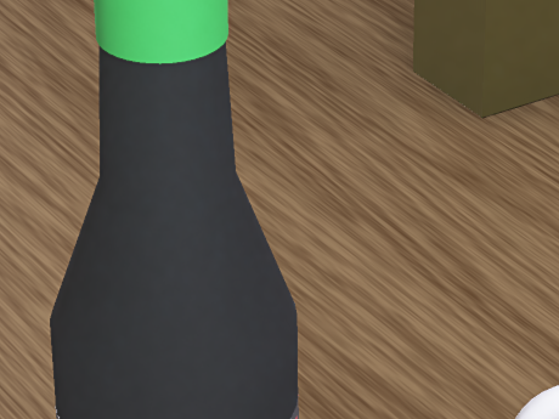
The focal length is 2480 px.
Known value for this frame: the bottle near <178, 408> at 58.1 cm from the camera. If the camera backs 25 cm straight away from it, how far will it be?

83.1 cm.

